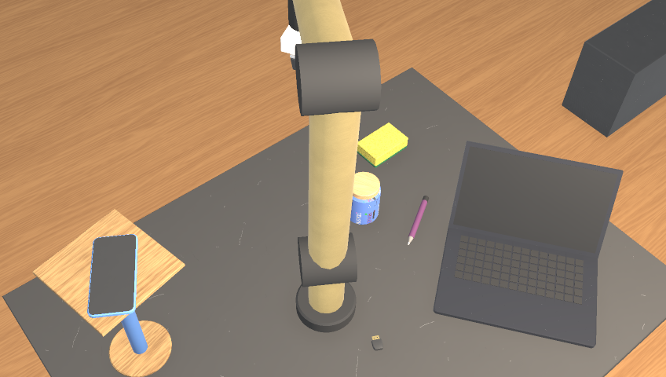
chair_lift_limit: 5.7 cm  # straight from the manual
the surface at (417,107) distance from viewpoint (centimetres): 187.6
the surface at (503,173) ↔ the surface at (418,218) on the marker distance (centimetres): 21.3
